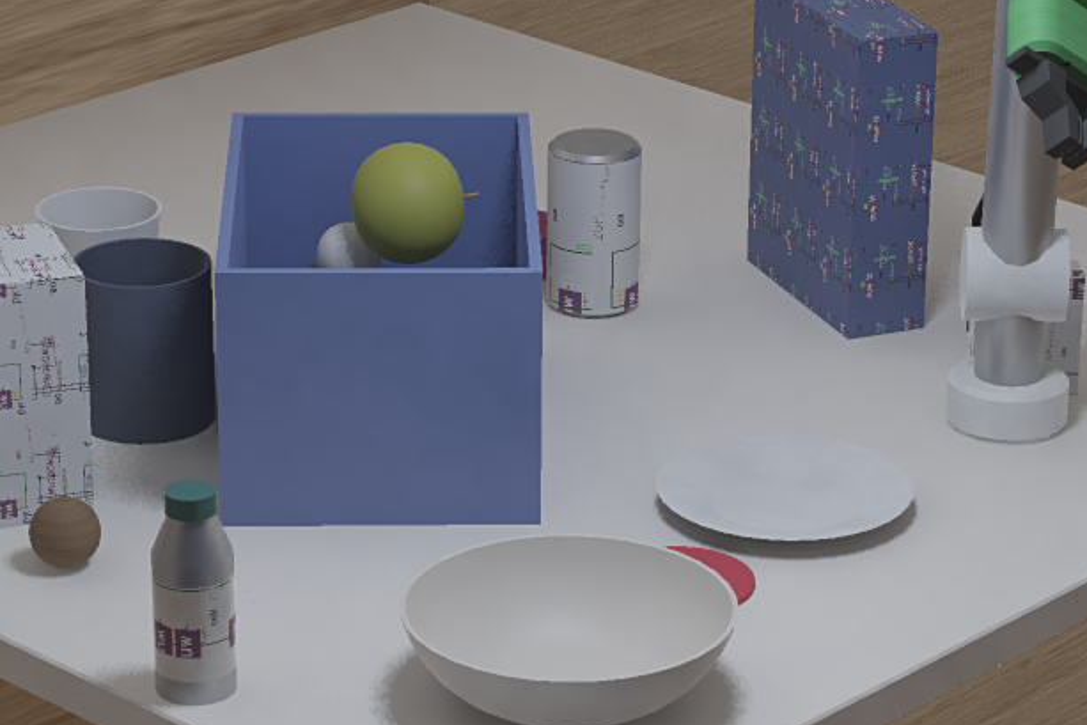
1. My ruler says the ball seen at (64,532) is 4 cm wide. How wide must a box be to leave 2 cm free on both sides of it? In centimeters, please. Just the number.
8
